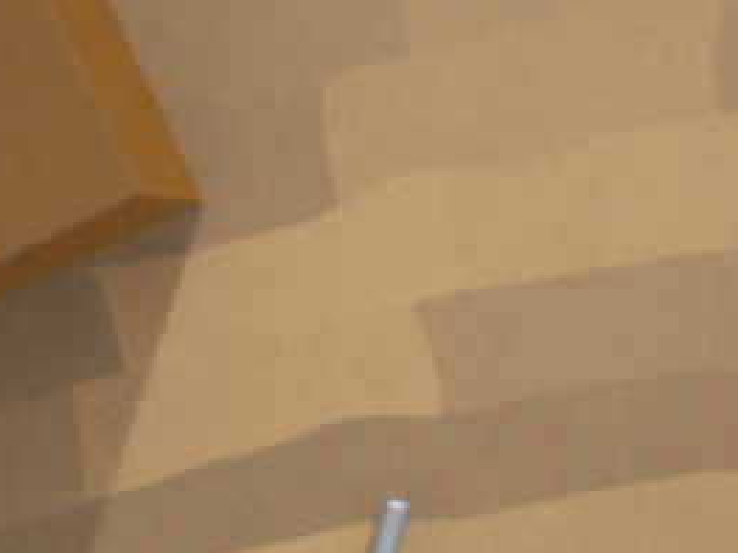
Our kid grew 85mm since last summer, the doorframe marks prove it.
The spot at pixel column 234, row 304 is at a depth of 263mm.
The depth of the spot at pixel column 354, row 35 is 260mm.
